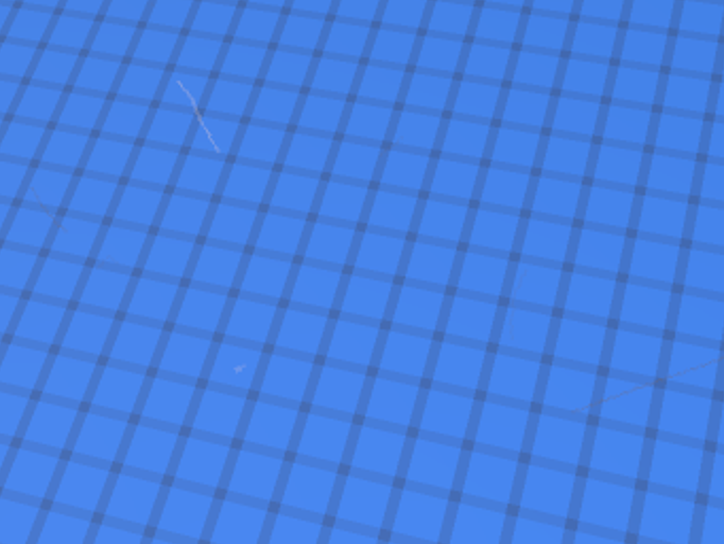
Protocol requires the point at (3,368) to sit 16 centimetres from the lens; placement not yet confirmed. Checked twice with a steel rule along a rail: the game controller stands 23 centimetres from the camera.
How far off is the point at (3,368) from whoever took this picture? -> 20.6 centimetres.
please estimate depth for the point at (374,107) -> 23 centimetres.
